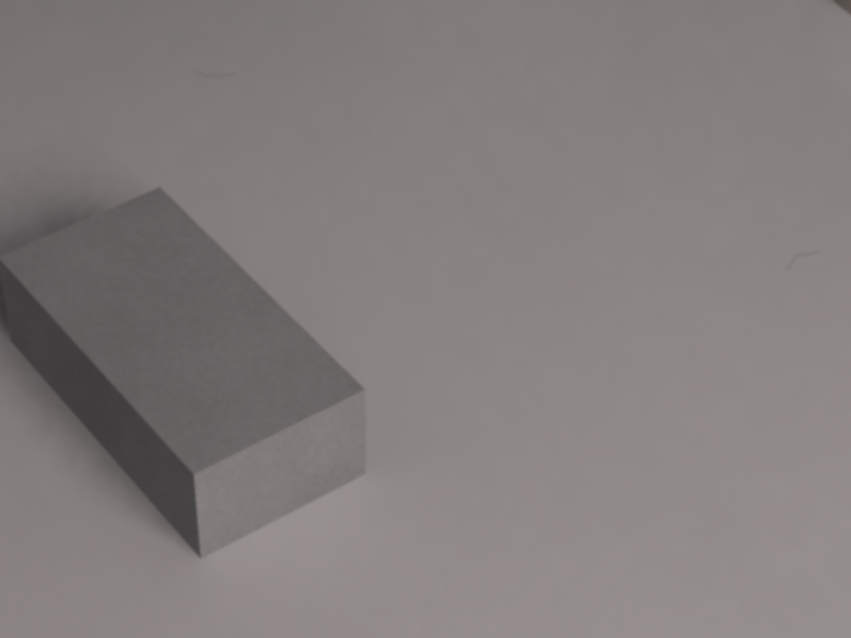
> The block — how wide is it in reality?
0.029 meters
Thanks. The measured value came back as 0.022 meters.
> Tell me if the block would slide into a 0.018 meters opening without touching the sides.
nope
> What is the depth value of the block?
0.226 meters
